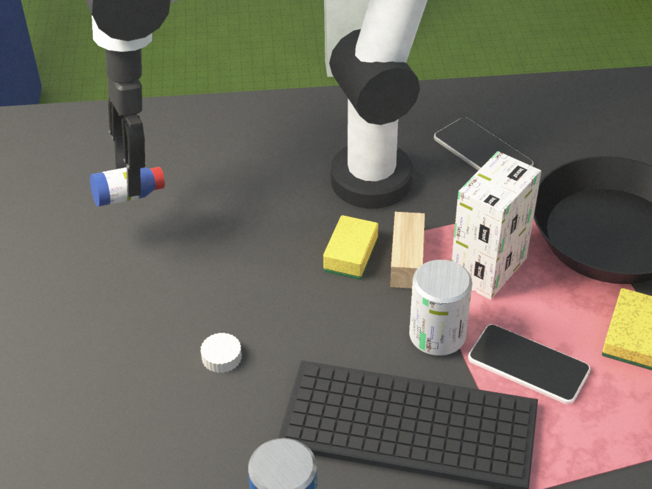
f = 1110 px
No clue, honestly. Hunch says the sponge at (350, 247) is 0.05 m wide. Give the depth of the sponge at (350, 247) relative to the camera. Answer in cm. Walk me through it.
Actual size ≈ 6.0 cm
Edge pixels: (330, 239), (370, 255)
Size in pixels = √((370 - 330)² + (255 - 239)²) = 43 px
Depth = focal length × actual size / size in pixels = 1110 × 6.0 / 43 = 154.9 cm
